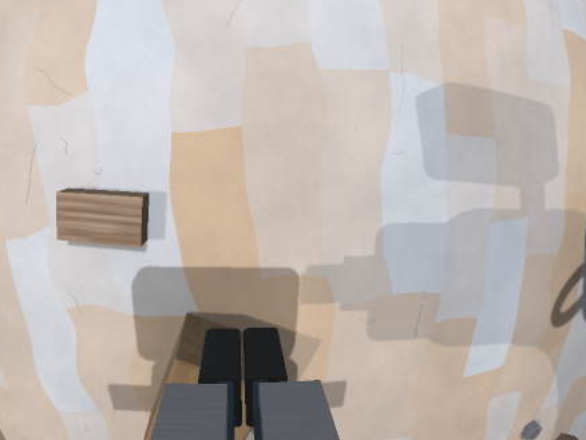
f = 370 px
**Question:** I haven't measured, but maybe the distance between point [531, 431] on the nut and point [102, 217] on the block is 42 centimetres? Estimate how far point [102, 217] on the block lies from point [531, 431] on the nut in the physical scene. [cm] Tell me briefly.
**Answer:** Somewhere around 33.7 centimetres.

